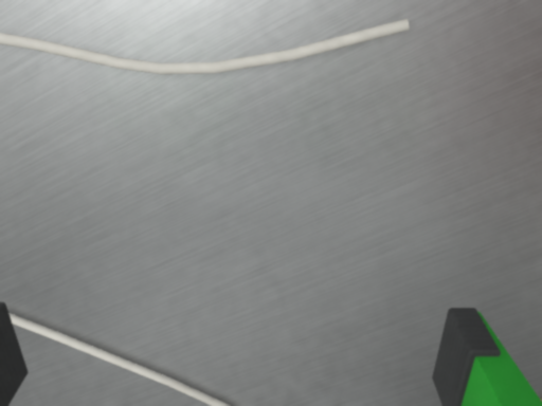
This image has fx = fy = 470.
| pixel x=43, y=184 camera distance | 18.5 centimetres |
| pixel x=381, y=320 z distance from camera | 21.2 centimetres |
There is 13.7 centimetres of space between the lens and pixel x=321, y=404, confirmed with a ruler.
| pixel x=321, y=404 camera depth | 13.7 centimetres |
